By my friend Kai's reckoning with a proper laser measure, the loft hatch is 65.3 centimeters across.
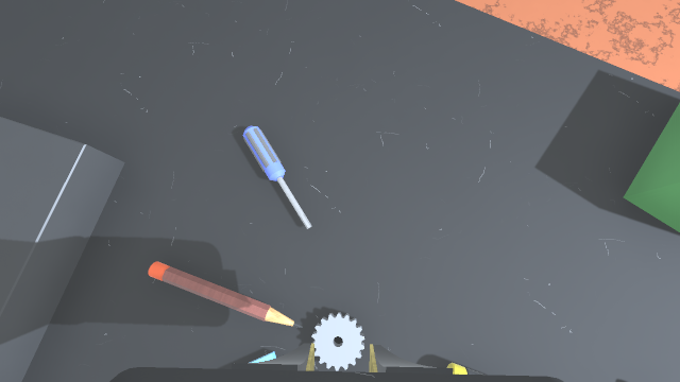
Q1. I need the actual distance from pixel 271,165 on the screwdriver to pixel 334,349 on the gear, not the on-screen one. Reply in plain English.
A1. Around 12.9 centimeters, point to point.

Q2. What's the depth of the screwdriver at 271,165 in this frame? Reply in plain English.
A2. About 25 centimeters.

